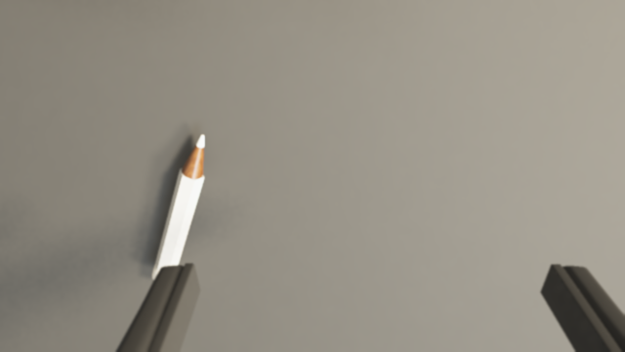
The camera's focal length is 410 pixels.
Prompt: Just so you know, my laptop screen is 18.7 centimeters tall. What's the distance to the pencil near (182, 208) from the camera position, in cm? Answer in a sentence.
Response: It's about 18 centimeters away.

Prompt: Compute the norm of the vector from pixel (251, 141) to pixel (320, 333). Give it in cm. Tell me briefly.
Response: Approximately 12.4 centimeters.

